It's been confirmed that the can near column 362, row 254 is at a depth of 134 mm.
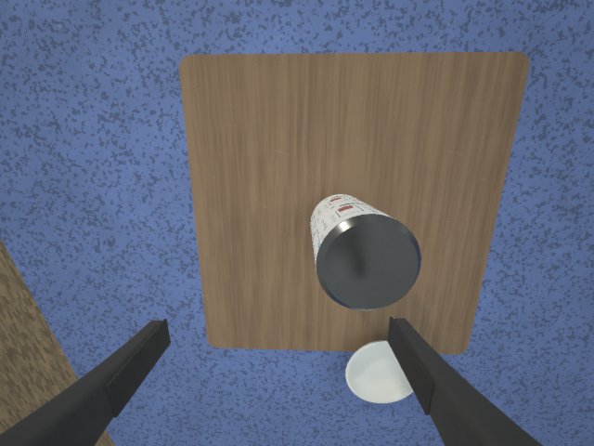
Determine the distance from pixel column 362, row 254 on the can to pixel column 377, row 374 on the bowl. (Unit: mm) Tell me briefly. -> 257 mm
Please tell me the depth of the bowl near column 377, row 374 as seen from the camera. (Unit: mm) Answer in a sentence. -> The depth is 298 mm.
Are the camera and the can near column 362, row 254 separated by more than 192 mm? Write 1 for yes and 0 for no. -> 0
